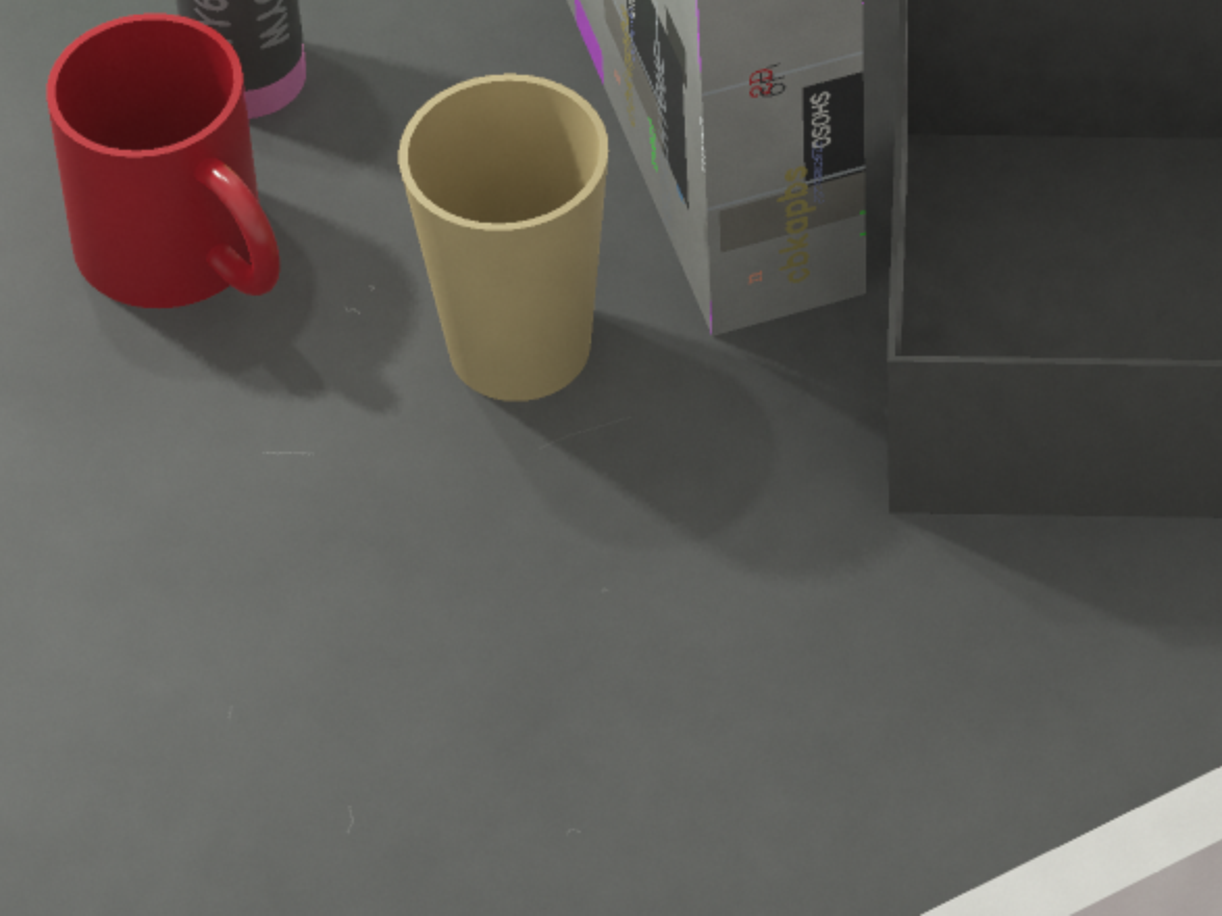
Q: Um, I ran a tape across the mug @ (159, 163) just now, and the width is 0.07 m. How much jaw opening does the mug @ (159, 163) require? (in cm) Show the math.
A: Actual span = 7.0 cm, as given
Answer: 7.0 cm
